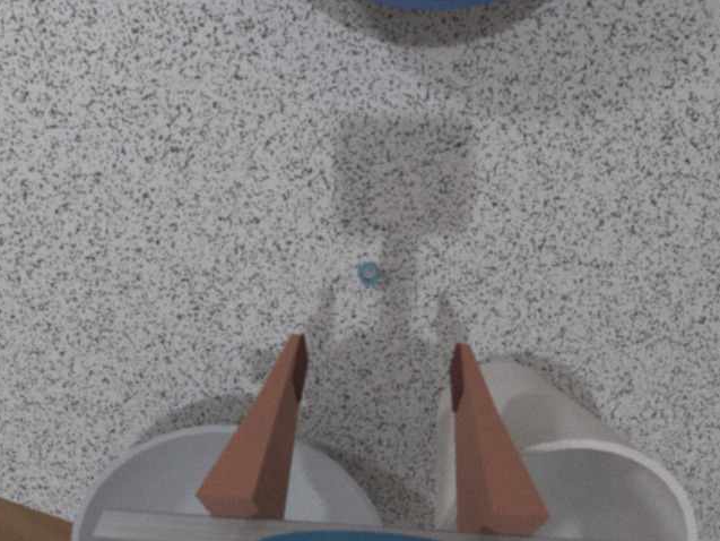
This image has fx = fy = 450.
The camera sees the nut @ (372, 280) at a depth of 21 cm.
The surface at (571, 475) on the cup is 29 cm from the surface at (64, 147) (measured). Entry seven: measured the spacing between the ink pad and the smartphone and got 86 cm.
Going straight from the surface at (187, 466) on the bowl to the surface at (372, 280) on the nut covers 14 cm.
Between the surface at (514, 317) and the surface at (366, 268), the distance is 8 cm.
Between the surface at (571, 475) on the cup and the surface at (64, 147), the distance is 29 cm.
